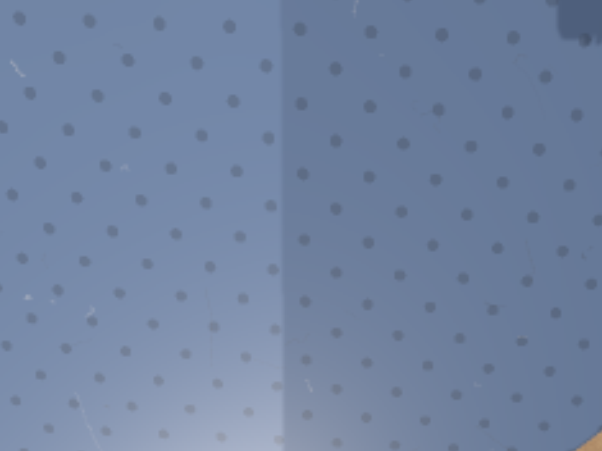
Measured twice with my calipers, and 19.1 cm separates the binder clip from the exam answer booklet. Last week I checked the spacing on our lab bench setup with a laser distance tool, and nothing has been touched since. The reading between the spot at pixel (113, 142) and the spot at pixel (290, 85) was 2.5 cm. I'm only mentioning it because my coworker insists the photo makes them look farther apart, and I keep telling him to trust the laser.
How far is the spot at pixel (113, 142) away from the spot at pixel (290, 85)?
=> From what you told me, 2.5 cm.
